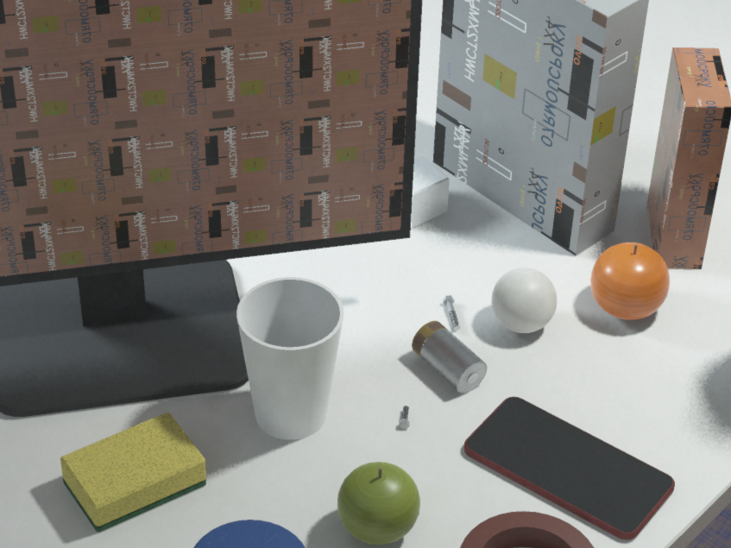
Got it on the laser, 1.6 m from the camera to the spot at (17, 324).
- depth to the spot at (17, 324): 1.6 m
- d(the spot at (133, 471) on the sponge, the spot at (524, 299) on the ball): 0.4 m
